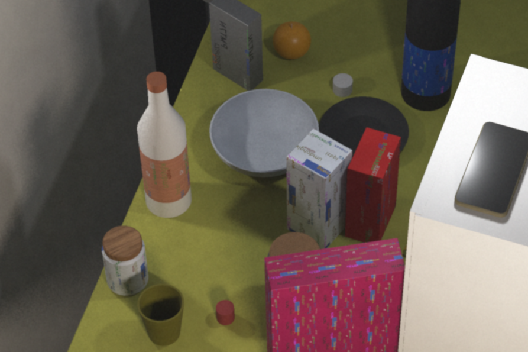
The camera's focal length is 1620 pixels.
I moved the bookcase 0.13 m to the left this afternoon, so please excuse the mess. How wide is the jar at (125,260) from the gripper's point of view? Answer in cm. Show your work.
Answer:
Depth ≈ 252.2 cm
Endpoints: (104, 263), (146, 257)
Span in pixels = √((146 − 104)² + (263 − 257)²) = 42 px
True span = depth × span in pixels ÷ focal length = 252.2 × 42 ÷ 1620 = 6.5 cm
